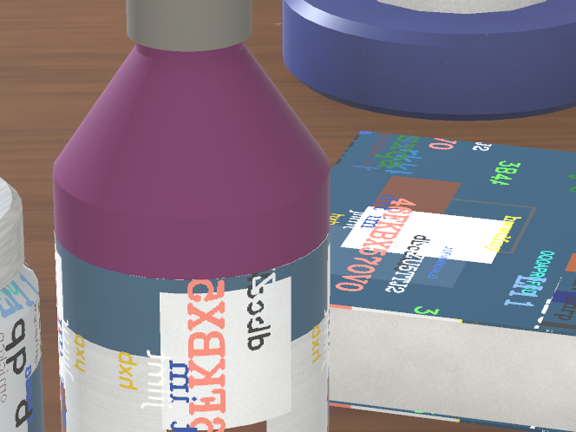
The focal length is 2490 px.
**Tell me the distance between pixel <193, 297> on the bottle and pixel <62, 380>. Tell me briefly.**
~5.4 cm

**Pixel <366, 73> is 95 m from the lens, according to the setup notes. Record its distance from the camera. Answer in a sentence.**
I think there's been a mix-up: it looks like 95.3 cm, not 95 m.

